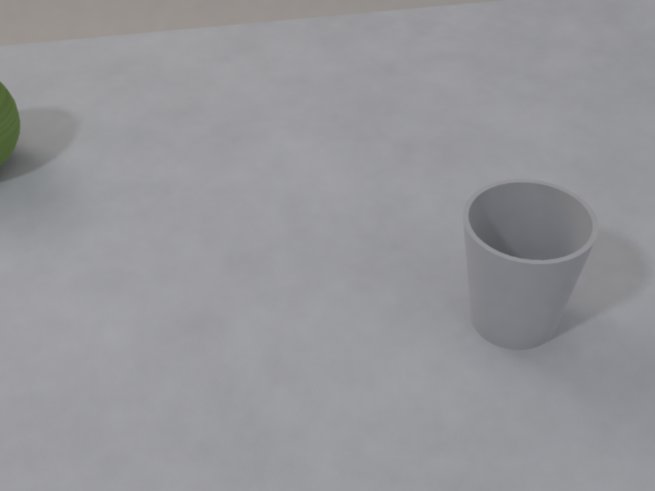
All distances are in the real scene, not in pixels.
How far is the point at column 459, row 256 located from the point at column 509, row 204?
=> Around 7 cm, point to point.
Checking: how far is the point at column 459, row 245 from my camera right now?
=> The camera is 56 cm from the point at column 459, row 245.
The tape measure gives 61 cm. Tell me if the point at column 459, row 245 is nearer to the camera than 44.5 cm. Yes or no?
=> No
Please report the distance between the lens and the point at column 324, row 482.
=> The depth is 46.6 cm.
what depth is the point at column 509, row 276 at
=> 48.4 cm from the camera.
